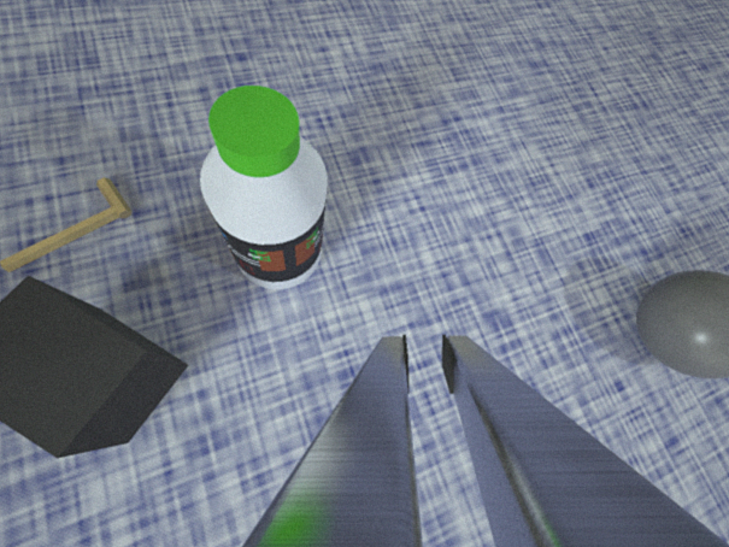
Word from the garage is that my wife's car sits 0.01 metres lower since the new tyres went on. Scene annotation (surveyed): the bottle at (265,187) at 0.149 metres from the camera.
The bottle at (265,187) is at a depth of 0.149 metres.
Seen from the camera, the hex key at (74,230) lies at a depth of 0.231 metres.
